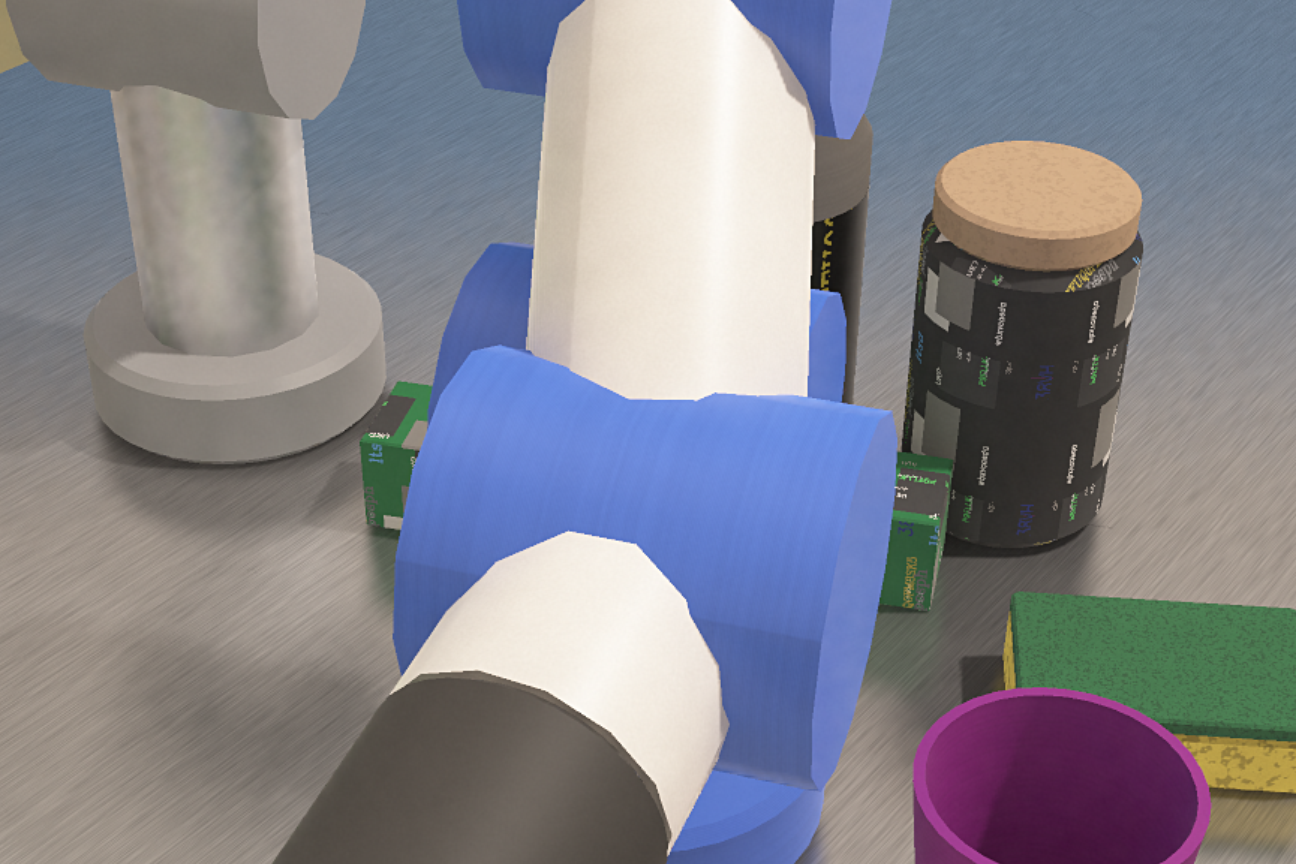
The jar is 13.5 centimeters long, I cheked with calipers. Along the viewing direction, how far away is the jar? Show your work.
Real size = 13.5 cm (given)
Edge pixels: (1001, 547), (1042, 142)
Apparent size = √((1042 − 1001)² + (547 − 142)²) = 407 px
Focal length ≈ 2140 px
Distance = focal length × real size ÷ apparent size = 2140 × 13.5 ÷ 407 = 71.0 cm
